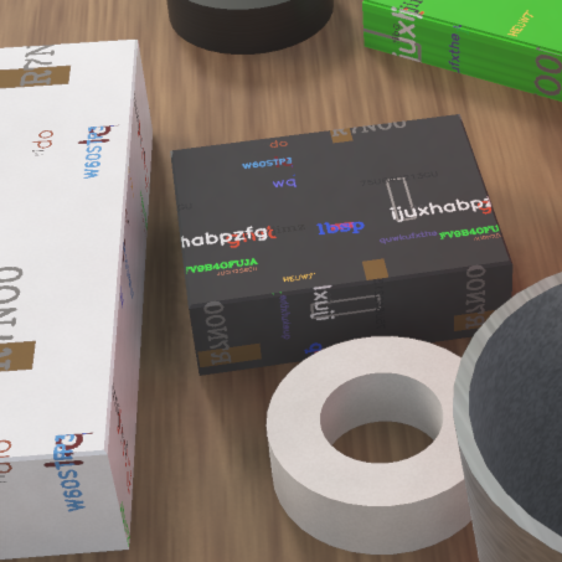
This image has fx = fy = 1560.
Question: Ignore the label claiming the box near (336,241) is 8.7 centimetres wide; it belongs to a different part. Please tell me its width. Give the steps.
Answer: Depth ≈ 44.2 cm
Endpoints: (184, 263), (496, 218)
Apparent size = √((496 - 184)² + (263 - 218)²) = 315 px
Physical size = depth × apparent size / focal length = 44.2 × 315 / 1560 = 8.9 cm
